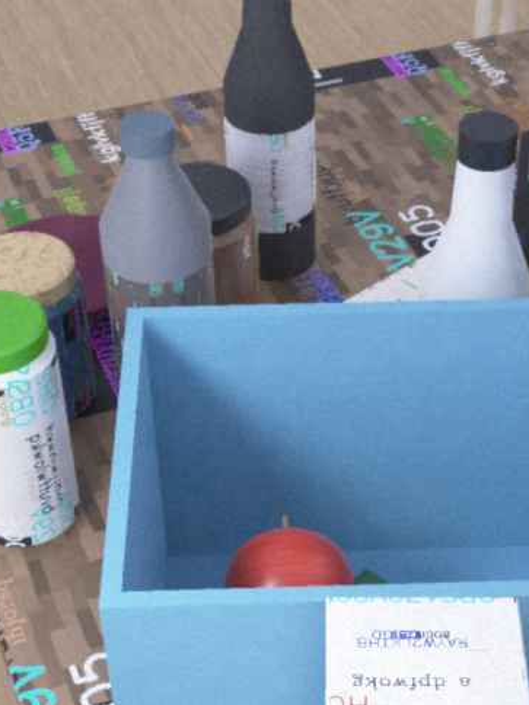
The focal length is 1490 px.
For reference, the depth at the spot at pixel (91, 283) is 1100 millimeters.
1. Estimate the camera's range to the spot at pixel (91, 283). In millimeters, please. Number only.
1100
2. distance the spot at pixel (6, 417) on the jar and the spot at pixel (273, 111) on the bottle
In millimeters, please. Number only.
314
